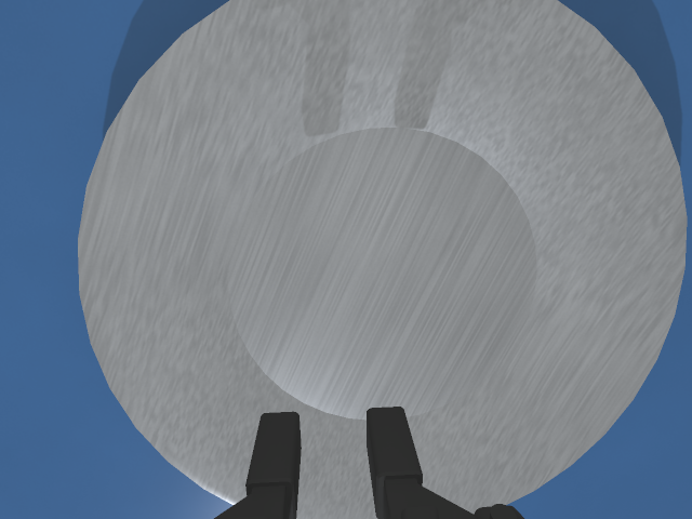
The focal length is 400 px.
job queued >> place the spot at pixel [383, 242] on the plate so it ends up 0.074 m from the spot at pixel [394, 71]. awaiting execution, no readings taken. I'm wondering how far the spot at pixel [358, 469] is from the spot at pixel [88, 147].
0.154 m
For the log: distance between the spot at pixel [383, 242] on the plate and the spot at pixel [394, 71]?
0.055 m
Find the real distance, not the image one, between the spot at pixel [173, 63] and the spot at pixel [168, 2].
0.028 m
